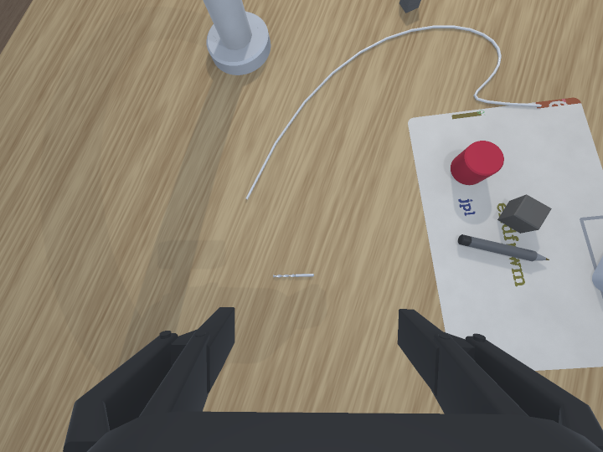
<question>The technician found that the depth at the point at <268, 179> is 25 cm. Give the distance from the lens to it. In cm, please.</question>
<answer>That's 25 cm.</answer>
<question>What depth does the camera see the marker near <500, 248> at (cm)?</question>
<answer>Depth: 21.2 cm.</answer>
